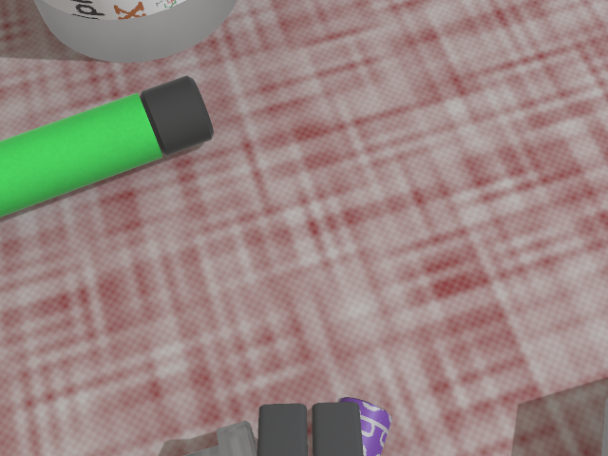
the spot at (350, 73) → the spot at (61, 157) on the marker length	6.9 centimeters
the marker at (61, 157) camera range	16.1 centimeters
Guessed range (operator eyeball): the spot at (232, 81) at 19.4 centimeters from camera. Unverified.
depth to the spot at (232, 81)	18.5 centimeters
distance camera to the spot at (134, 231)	16.8 centimeters
